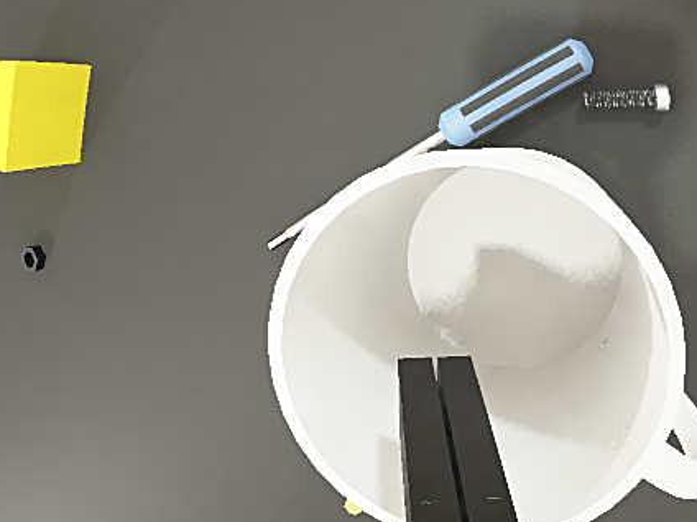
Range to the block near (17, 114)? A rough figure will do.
0.23 m
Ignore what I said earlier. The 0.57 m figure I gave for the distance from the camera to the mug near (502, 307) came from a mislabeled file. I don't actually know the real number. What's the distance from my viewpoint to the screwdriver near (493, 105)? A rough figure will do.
0.2 m
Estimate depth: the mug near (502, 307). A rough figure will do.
0.22 m
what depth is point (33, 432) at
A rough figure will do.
0.33 m
